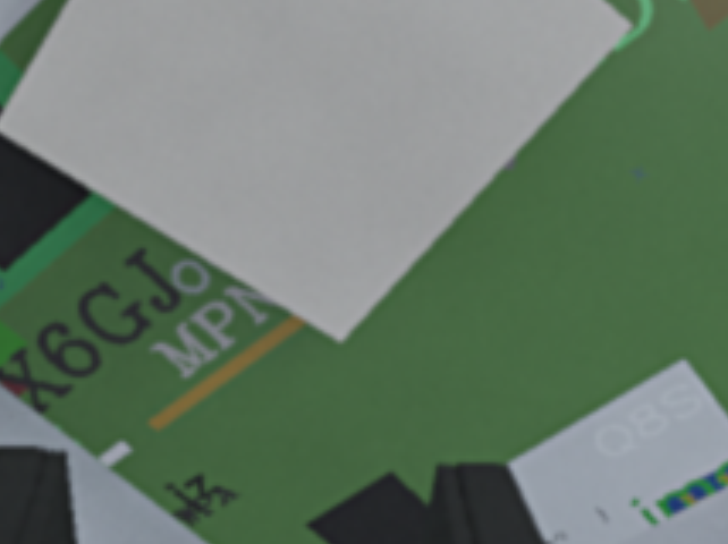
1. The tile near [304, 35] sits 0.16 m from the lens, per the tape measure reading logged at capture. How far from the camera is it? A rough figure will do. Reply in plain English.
I'll go with the given 0.16 m.
